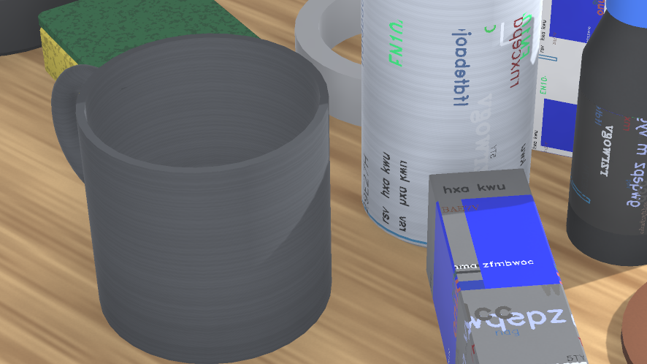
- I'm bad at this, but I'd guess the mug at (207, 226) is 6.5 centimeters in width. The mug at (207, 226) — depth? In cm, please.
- 52.7 centimetres
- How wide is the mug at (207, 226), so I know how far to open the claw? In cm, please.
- 8.7 centimetres
